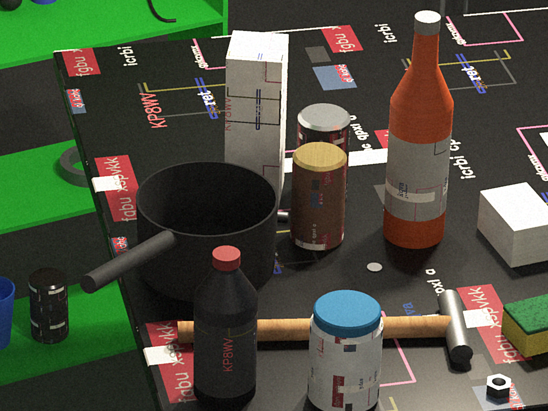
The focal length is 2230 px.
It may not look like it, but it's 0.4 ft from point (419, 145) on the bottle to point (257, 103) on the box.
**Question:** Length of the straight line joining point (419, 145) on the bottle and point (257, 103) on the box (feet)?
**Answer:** 0.4

